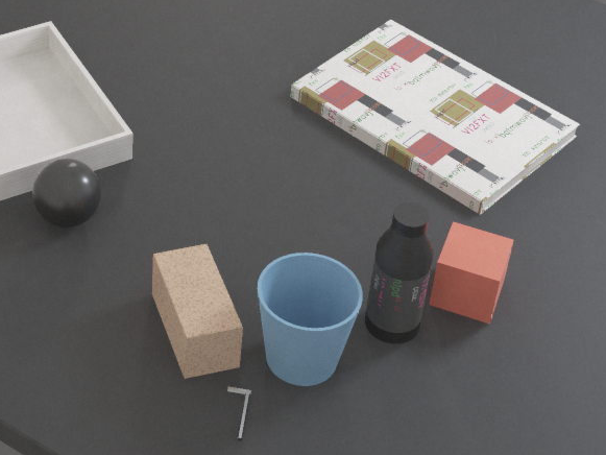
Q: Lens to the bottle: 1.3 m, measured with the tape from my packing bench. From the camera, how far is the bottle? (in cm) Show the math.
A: Depth ≈ 130.0 cm (as stated)
There's nothing to calculate: the depth is 130.0 cm.
